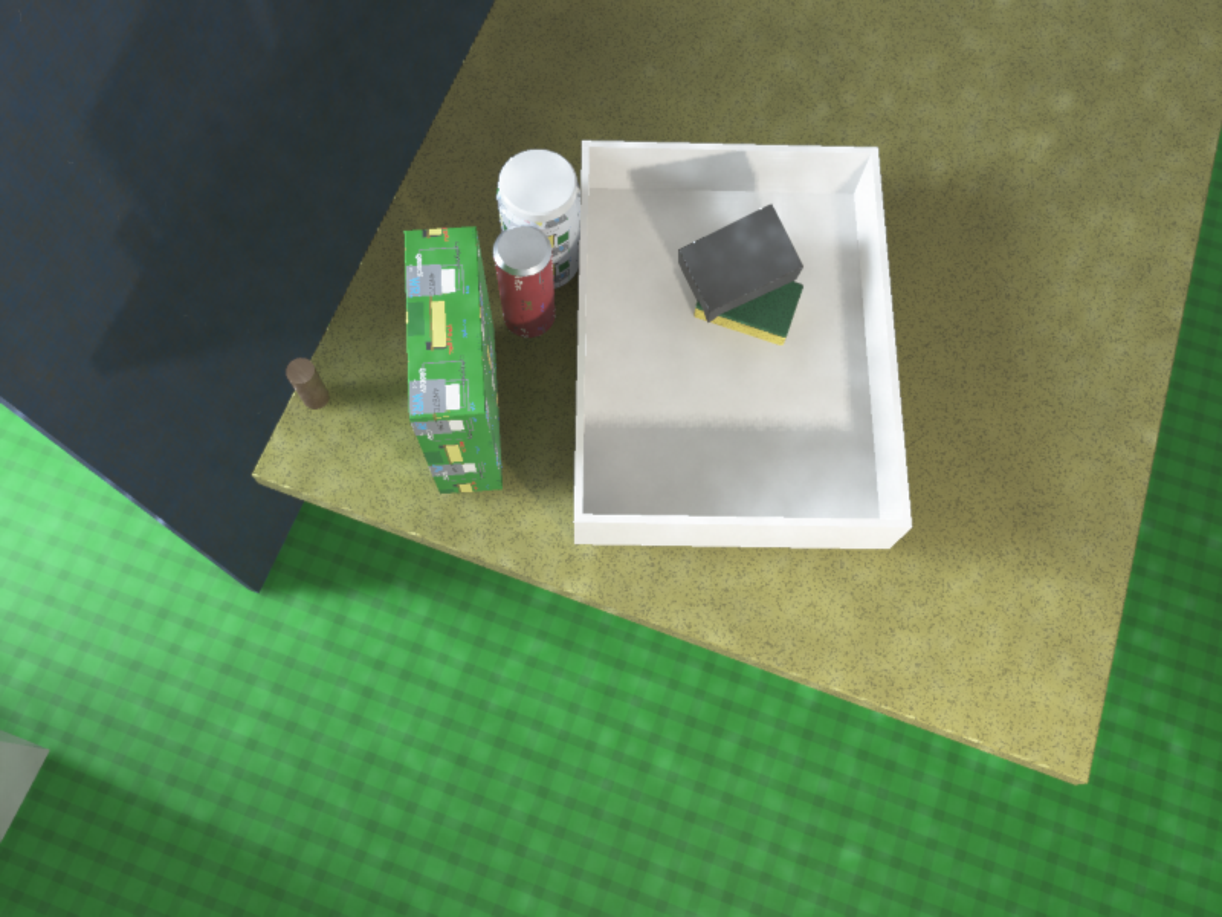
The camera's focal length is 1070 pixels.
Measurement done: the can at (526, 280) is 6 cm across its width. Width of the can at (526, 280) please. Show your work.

Physical size = 6.0 cm (from the question)
No estimate is needed, so the answer is 6.0 cm.
